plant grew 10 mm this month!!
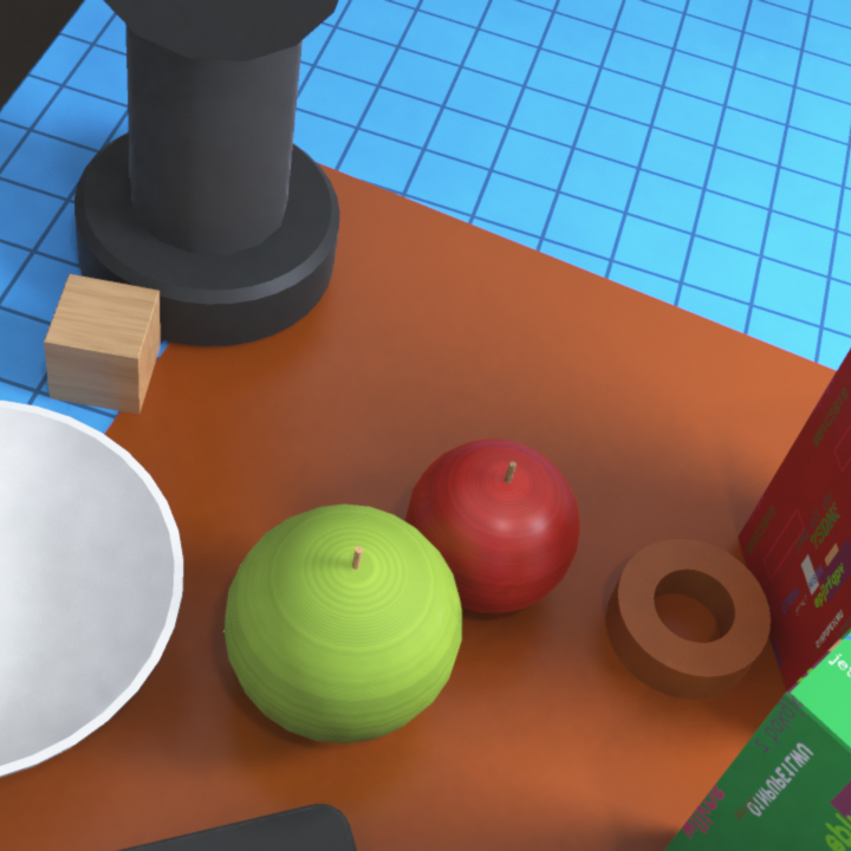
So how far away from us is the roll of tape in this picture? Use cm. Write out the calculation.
True size ≈ 5.9 cm
Edge pixels: (616, 583), (758, 654)
Size in pixels = √((758 - 616)² + (654 - 583)²) = 159 px
Focal length ≈ 1420 px
Distance from the camera = focal length · true size / size in pixels = 1420 · 5.9 / 159 = 52.7 cm
